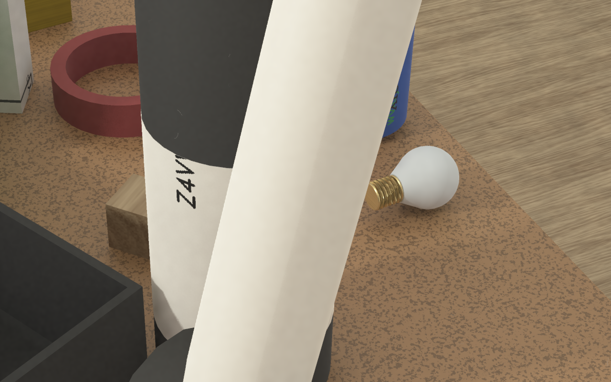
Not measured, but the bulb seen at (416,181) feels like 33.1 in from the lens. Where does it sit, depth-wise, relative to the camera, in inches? 28.8 in
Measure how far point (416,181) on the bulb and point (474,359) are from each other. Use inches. 4.7 in
